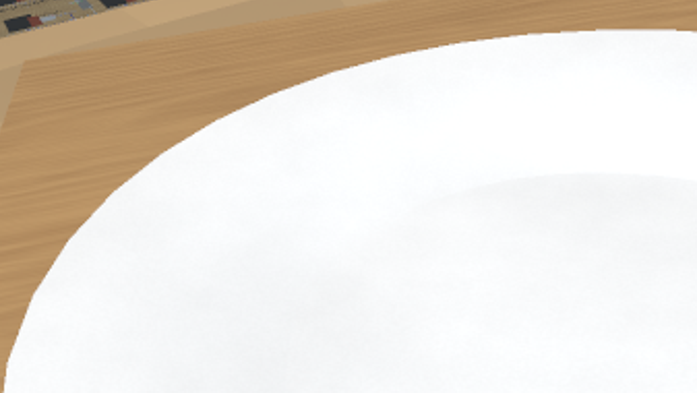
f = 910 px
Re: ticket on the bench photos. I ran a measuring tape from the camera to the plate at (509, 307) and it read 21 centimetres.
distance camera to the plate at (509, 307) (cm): 21
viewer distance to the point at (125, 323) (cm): 19.5
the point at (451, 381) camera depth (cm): 19.1
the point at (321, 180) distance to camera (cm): 25.2
